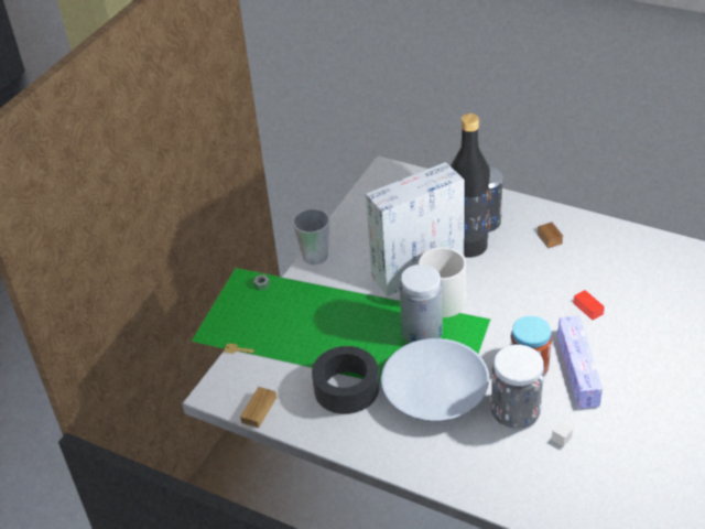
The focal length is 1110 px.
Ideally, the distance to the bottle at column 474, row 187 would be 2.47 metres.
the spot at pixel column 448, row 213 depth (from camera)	2.02 metres
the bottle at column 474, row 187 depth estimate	2.02 metres
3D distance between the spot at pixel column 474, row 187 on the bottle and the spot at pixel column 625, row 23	2.35 metres
